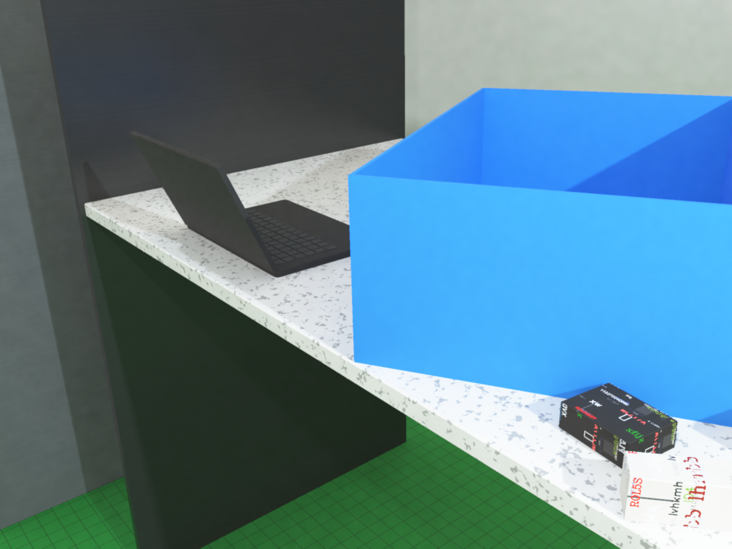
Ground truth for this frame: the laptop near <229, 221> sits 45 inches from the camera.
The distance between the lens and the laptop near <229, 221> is 45 inches.
